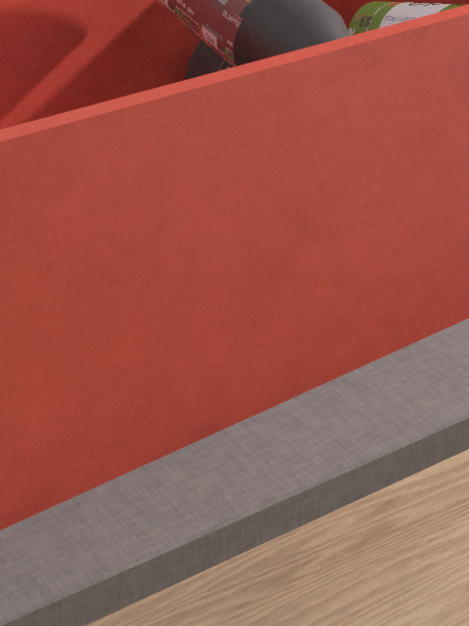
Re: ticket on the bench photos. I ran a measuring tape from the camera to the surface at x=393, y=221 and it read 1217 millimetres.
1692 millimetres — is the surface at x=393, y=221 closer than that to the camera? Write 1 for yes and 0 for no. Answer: 1
